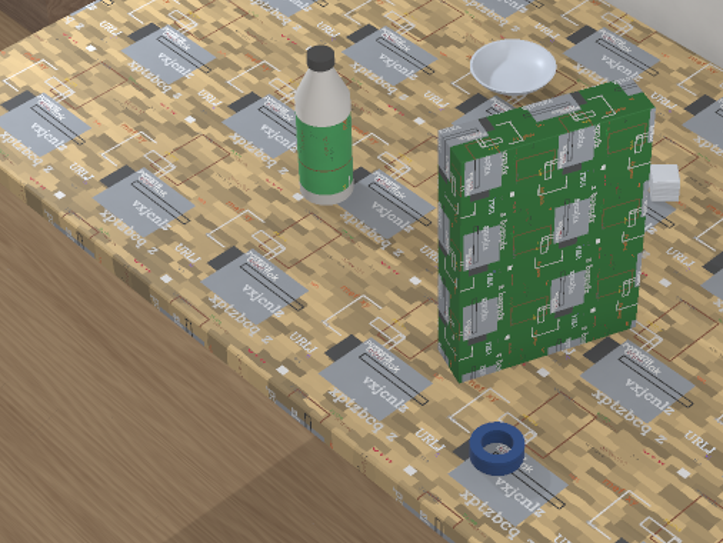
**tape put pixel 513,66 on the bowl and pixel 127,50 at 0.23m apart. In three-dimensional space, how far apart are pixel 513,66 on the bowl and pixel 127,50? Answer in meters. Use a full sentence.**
Going straight from pixel 513,66 on the bowl to pixel 127,50 covers 0.23m.

